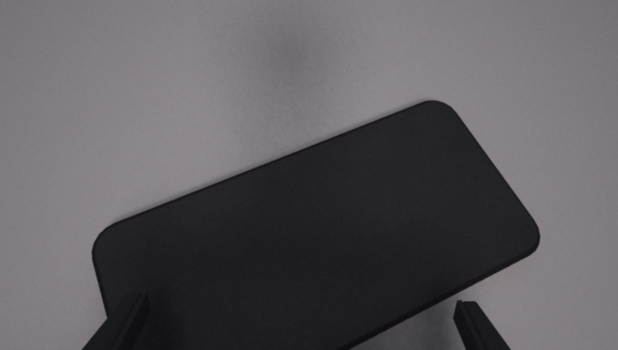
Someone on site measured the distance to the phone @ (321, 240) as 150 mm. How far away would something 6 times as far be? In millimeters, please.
That comes to 900 mm.

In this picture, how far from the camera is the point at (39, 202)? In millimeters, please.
The camera is 161 mm from the point at (39, 202).

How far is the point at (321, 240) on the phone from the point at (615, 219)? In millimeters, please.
Straight line: 120 mm.

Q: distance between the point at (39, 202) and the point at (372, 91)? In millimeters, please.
144 mm

